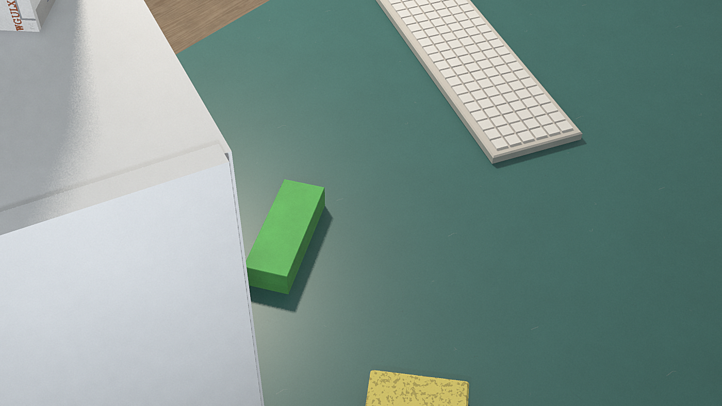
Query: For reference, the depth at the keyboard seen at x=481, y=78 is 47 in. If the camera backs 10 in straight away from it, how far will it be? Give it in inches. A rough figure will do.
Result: 57
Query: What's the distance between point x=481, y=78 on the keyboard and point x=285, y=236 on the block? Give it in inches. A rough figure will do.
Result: 16
